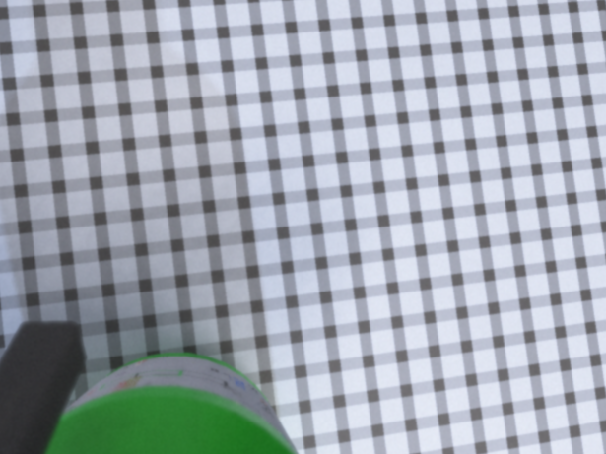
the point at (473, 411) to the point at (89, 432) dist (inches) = 5.4
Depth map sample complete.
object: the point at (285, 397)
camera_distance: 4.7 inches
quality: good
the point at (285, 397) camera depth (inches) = 4.7
